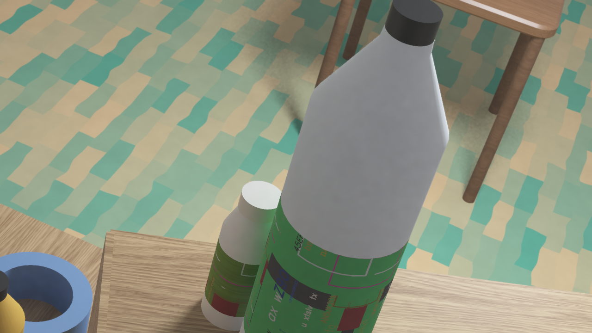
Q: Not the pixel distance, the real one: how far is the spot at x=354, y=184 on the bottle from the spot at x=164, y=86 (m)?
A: 1.978 metres
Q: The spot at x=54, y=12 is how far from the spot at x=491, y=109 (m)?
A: 1.066 metres
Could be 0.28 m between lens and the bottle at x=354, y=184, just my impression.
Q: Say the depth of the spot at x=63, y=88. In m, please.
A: 2.549 metres
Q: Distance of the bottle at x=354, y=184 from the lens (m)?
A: 0.7 metres
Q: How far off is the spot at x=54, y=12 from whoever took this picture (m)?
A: 2.766 metres
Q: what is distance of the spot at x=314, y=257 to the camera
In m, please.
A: 0.741 metres
